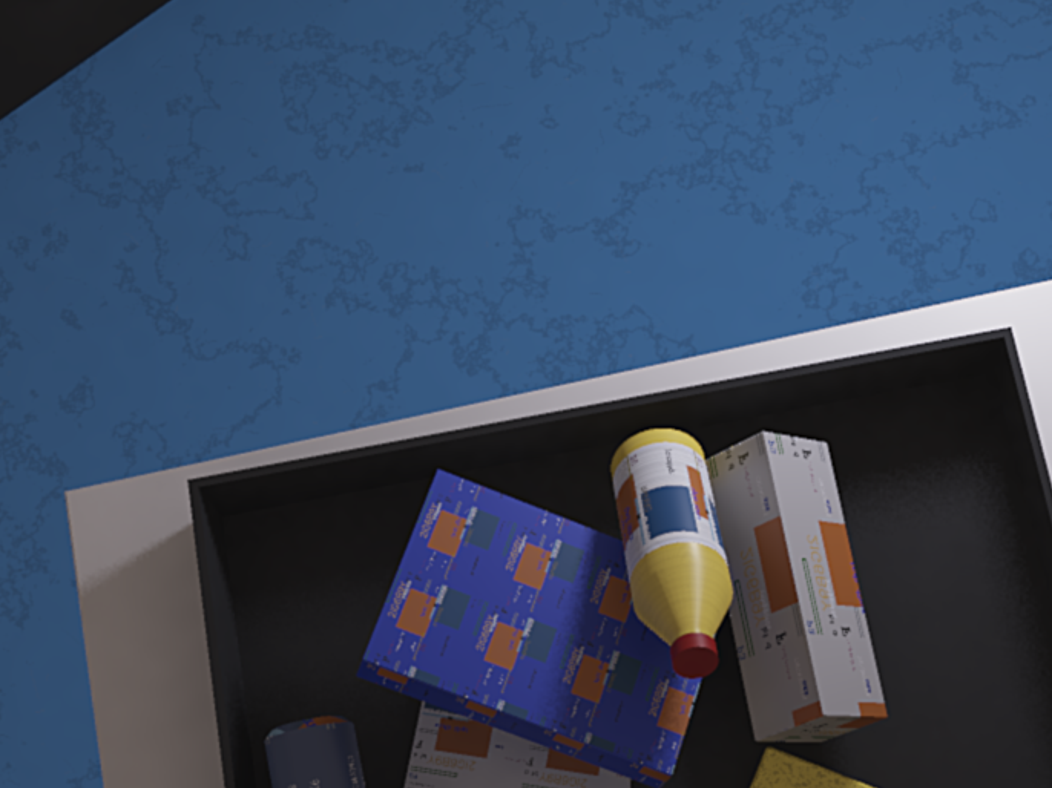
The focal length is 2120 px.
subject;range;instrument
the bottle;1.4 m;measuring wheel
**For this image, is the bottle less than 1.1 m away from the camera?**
no

